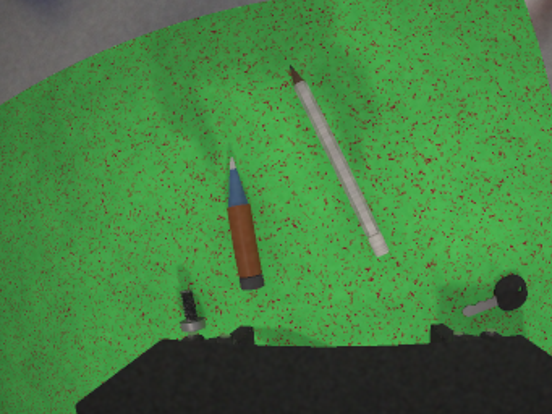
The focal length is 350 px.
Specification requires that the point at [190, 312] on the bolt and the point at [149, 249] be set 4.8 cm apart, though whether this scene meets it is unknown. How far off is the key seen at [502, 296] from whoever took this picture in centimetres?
19.5 cm
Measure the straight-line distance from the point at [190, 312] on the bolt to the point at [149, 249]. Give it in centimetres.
6 cm
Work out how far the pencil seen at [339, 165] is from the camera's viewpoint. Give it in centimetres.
21.9 cm
